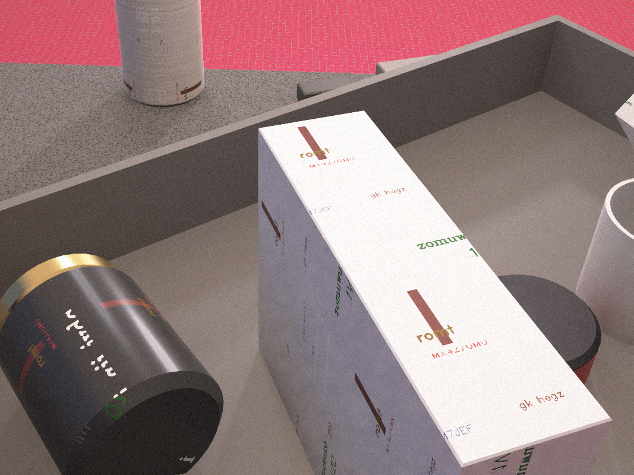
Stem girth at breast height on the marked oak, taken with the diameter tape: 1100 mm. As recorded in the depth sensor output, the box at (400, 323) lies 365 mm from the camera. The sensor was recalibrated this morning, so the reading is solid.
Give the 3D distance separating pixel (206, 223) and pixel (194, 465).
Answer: The segment joining pixel (206, 223) and pixel (194, 465) has a length of 244 mm.
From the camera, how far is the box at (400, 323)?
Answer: The distance between the lens and the box at (400, 323) is 365 mm.
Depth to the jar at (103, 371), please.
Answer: The range from the camera to the jar at (103, 371) is 452 mm.
